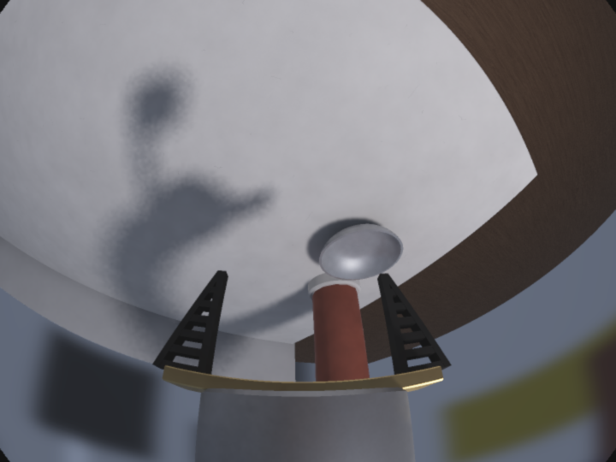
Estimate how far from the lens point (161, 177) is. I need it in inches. 8.6 inches
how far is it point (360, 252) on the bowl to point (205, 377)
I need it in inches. 11.1 inches
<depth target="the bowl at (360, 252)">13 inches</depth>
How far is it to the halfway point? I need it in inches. 6.5 inches
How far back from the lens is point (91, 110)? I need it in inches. 5.8 inches
